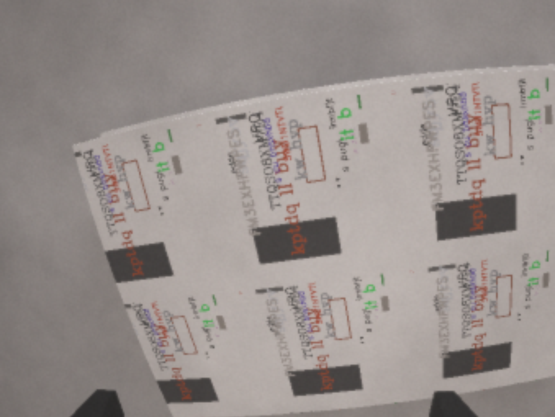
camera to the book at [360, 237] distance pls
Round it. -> Approximately 14 centimeters.
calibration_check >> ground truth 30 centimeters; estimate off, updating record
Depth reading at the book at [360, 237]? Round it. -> The depth is 30 centimeters.
